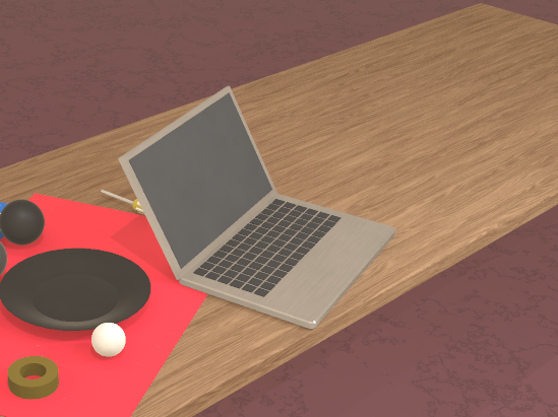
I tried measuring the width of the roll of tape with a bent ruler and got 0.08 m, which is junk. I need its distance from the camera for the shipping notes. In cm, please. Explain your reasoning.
Actual size: about 5.9 cm
Endpoints: (8, 377), (58, 377)
Size in the image = 58 - 8 = 50 px
Focal length: about 1030 px
Distance = focal length * actual size / size in the image = 1030 * 5.9 / 50 = 121.5 cm
